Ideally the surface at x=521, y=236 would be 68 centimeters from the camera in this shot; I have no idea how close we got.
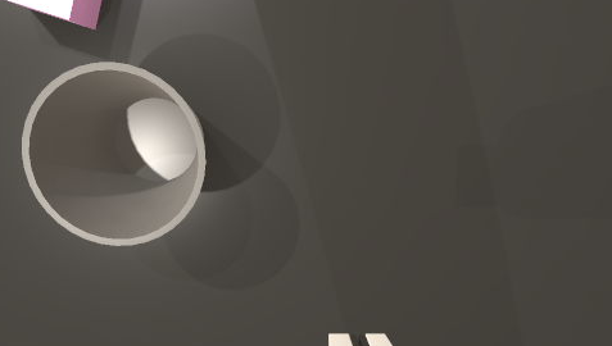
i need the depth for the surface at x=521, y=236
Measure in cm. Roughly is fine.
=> around 31 centimeters
